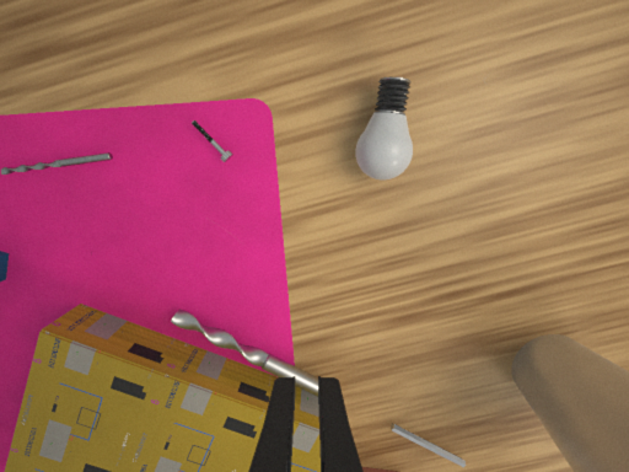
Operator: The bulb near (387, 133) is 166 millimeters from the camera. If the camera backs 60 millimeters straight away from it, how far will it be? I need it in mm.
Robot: 226 millimeters
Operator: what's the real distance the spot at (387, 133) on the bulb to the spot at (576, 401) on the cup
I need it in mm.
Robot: 173 millimeters
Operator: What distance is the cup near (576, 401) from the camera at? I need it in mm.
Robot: 175 millimeters
